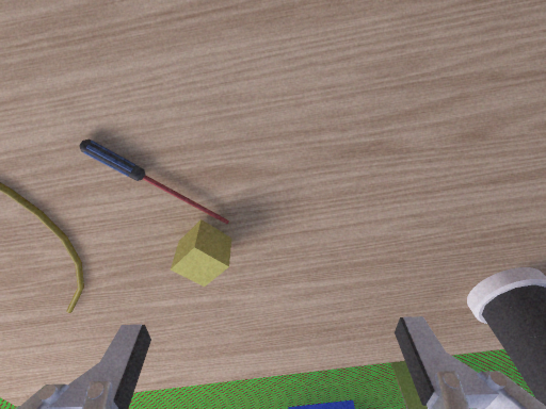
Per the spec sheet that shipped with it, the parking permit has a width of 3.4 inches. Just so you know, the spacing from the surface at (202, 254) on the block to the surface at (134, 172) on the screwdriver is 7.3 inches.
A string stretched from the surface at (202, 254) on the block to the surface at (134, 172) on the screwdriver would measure 7.3 inches.
